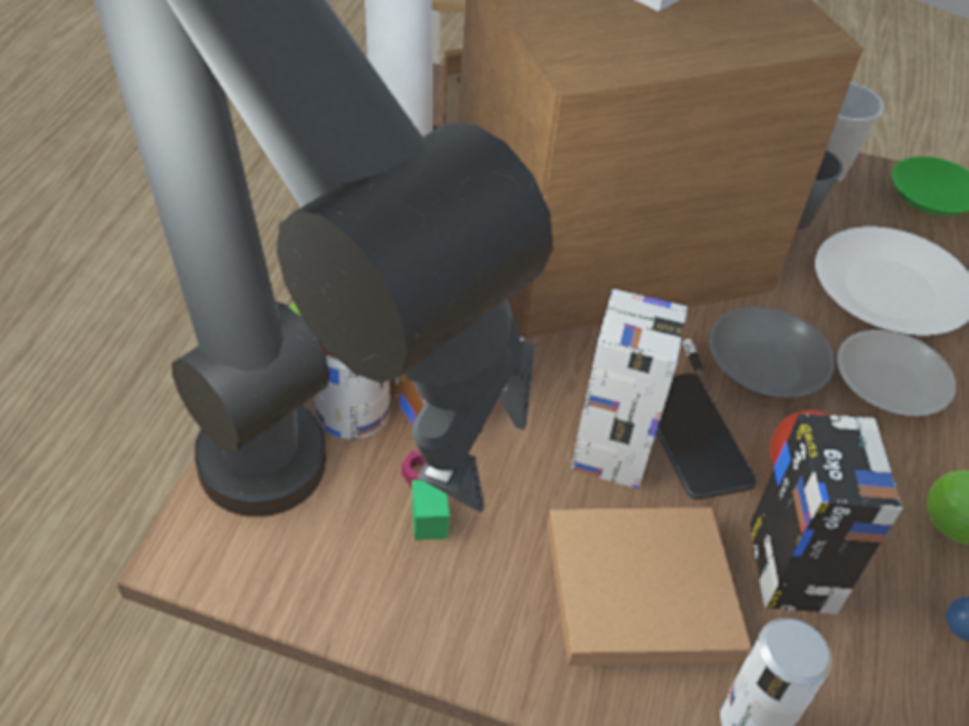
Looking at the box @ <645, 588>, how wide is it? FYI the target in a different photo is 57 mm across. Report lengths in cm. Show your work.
Distance from the camera ≈ 95.3 cm
Edge pixels: (556, 587), (733, 584)
Apparent size = sqrt((733 - 556)^2 + (587 - 584)^2) = 177 px
Focal length ≈ 1070 px
Real size = distance from the camera * apparent size / focal length = 95.3 * 177 / 1070 = 15.8 cm
